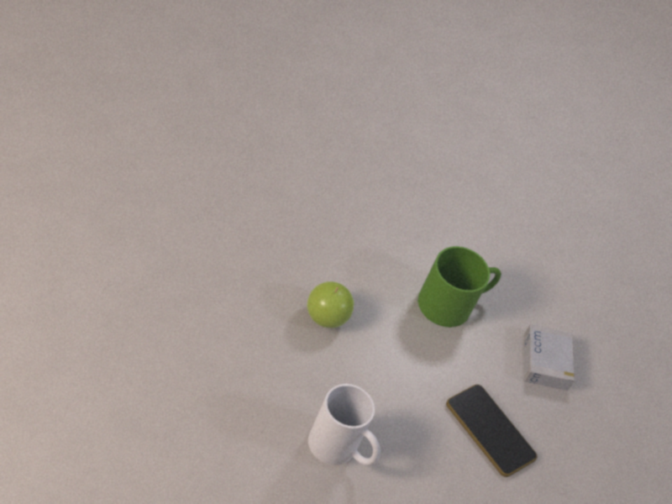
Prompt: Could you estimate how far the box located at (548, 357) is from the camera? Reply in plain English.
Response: 2.05 metres from the camera.

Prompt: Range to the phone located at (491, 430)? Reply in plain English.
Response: Approximately 1.96 metres.

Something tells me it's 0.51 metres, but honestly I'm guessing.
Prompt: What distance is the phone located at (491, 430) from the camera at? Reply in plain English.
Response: I'd say 1.96 metres.

